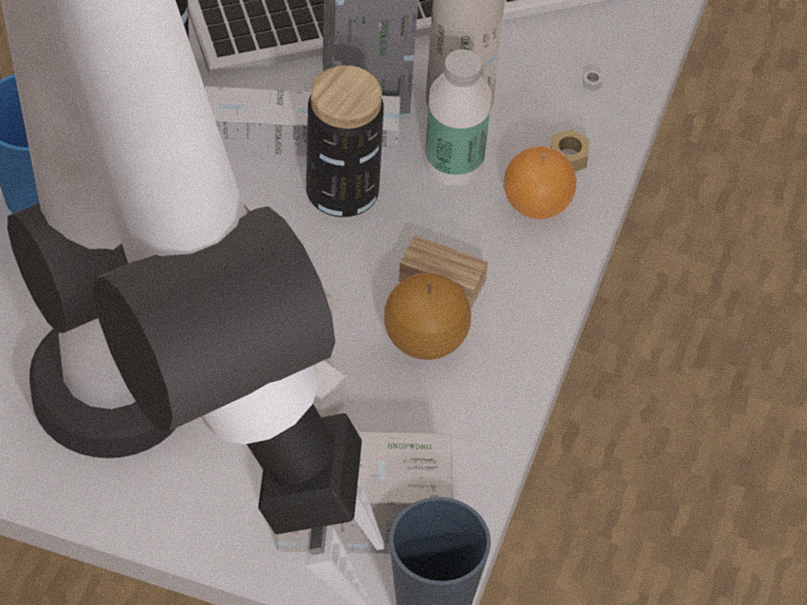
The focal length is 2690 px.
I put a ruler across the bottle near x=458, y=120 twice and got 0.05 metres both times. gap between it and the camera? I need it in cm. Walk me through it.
True size = 5.0 cm (as stated)
Endpoints: (428, 114), (489, 120)
Size in the image = √((489 − 428)² + (120 − 114)²) = 61 px
Distance from the camera = focal length × true size / size in the image = 2690 × 5.0 / 61 = 220.5 cm
